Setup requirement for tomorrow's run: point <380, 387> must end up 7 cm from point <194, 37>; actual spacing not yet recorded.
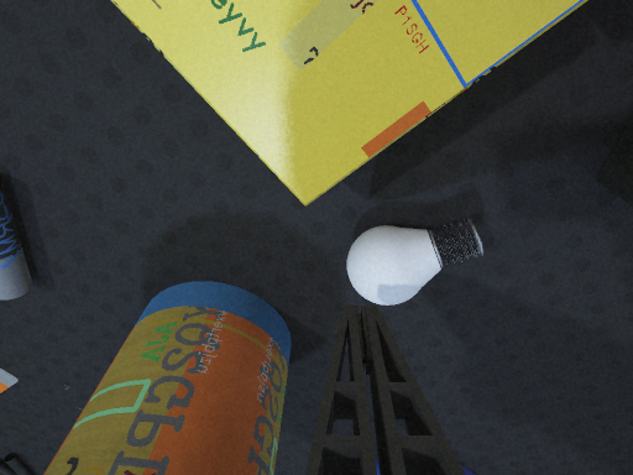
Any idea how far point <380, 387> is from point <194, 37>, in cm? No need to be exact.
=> 8
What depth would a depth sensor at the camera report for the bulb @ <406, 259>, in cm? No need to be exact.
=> 12
